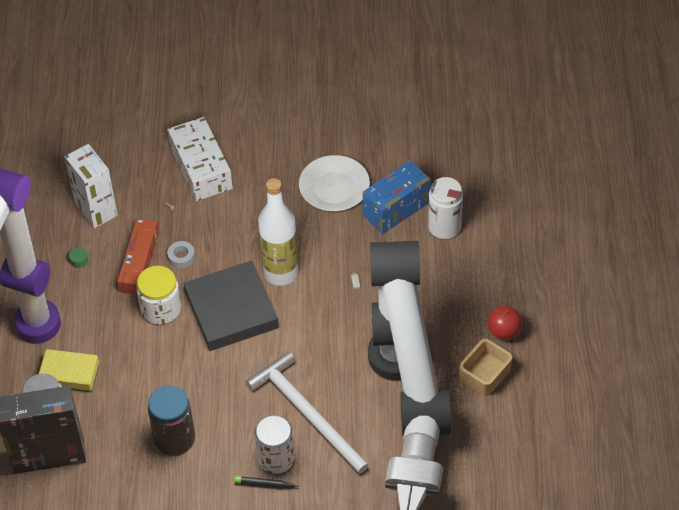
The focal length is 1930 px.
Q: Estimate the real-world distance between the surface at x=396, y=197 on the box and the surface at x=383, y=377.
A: Just about 0.4 meters.
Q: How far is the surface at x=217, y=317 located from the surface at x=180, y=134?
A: The distance is about 0.5 meters.
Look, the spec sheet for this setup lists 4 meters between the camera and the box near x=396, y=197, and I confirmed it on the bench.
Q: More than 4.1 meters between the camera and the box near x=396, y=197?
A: No.
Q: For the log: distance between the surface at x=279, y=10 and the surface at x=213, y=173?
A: It comes to 0.5 meters.
